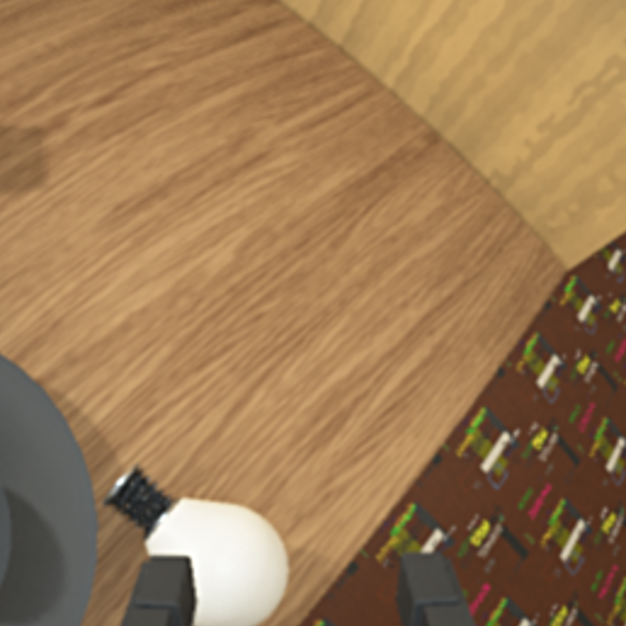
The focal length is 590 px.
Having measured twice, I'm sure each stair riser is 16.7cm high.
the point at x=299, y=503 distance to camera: 29.8cm
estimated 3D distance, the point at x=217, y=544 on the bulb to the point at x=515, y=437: 113.6cm
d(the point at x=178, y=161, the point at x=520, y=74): 28cm
